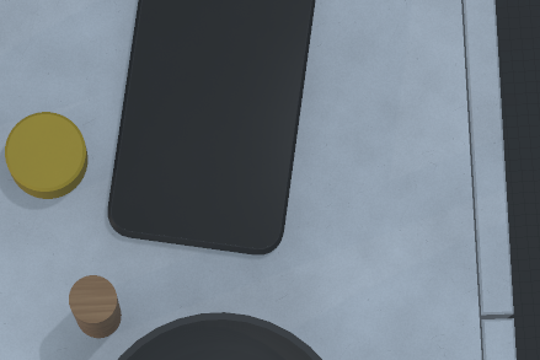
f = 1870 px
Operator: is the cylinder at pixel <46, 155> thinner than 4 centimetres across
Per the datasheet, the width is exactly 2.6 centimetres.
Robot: Yes
